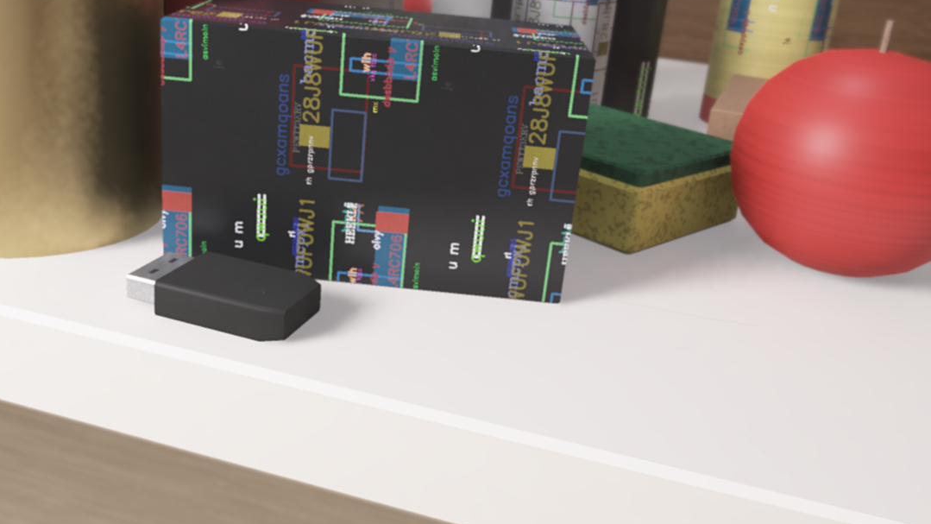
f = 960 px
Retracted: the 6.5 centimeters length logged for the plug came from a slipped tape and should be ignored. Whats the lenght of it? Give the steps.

Distance ≈ 26.1 cm
Opposite edges: (129, 272), (314, 314)
Size in pixels = sqrt((314 - 129)^2 + (314 - 272)^2) = 190 px
Actual size = distance * size in pixels / focal length = 26.1 * 190 / 960 = 5.2 cm
